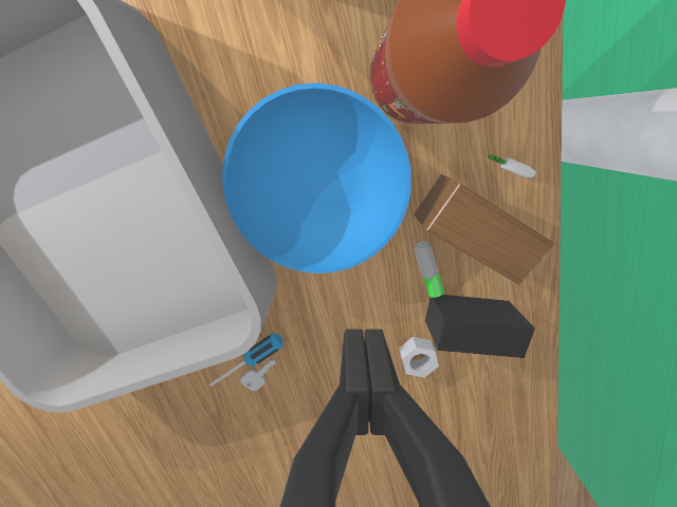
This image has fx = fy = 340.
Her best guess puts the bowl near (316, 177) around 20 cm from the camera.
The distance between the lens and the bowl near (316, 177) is 27.4 cm.
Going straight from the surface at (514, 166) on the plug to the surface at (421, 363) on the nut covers 19.9 cm.
